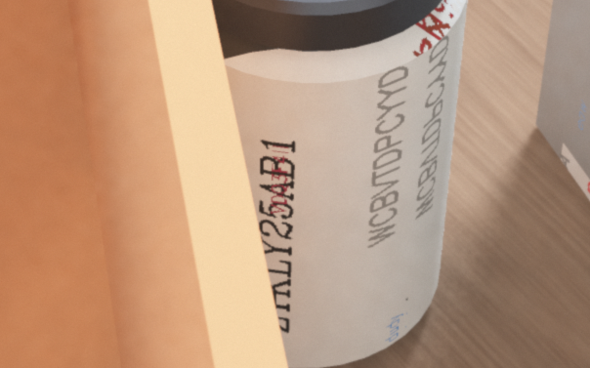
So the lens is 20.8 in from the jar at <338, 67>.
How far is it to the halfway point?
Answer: 10.4 in
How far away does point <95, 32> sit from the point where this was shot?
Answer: 22.1 in
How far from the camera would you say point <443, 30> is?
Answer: 21.2 in
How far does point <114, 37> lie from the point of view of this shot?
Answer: 19.1 in
